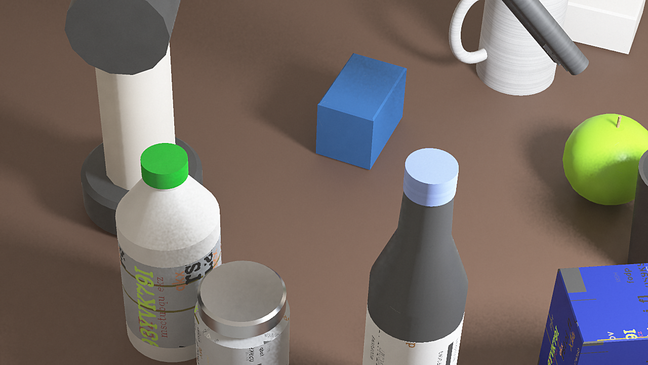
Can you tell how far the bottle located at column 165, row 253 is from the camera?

0.865 meters

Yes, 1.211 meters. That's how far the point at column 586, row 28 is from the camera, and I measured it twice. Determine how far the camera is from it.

1.211 meters

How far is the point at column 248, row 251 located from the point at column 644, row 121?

0.369 meters

